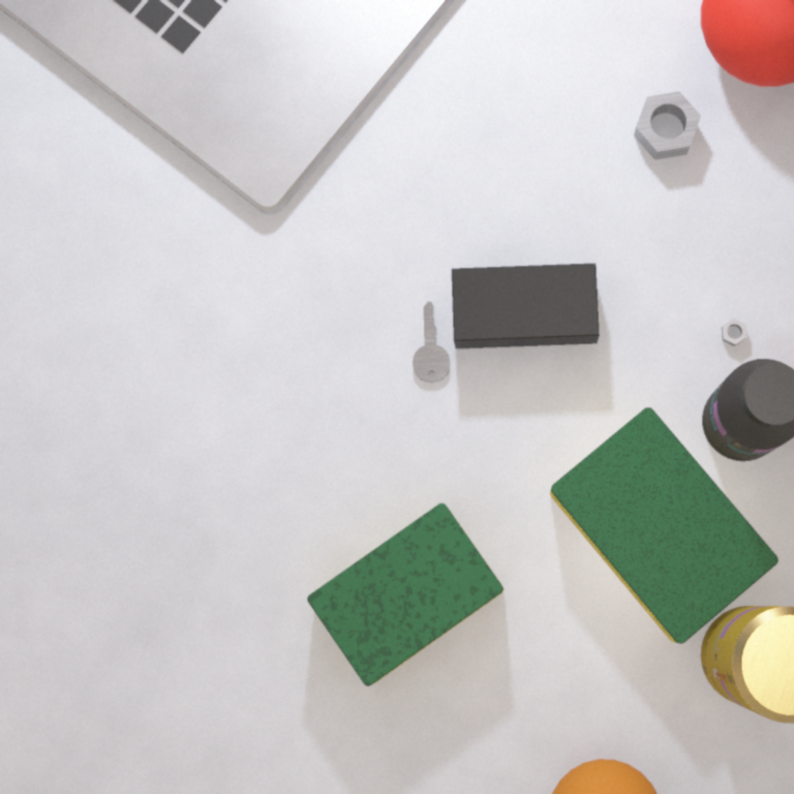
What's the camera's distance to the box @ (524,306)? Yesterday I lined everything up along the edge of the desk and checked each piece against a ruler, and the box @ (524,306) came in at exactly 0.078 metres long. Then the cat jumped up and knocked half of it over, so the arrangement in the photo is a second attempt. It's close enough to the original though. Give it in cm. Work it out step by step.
True span ≈ 7.8 cm (given)
Edge pixels: (453, 308), (597, 303)
Span in the image = √((597 - 453)² + (308 - 303)²) = 144 px
Focal length ≈ 1560 px
Depth = focal length × true span / span in the image = 1560 × 7.8 / 144 = 84.5 cm
